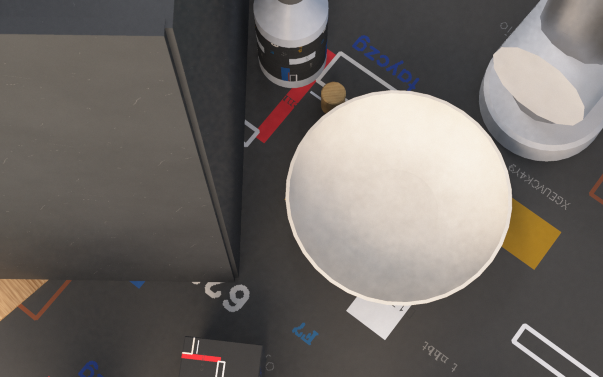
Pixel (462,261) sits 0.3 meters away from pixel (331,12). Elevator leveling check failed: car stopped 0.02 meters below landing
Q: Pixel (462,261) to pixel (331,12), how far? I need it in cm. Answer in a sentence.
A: It comes to 30 cm.
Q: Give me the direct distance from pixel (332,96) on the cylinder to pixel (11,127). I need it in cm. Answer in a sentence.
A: It comes to 45.6 cm.
